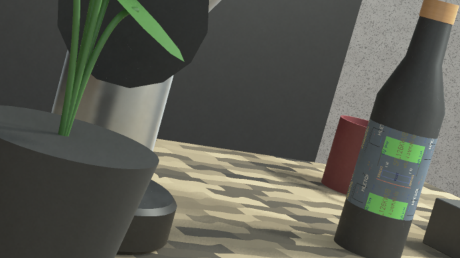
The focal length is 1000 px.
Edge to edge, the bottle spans 6 cm.
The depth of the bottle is 86 cm.
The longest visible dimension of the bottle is 23 cm.
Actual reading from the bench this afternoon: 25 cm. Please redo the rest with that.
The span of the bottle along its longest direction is 25 cm.
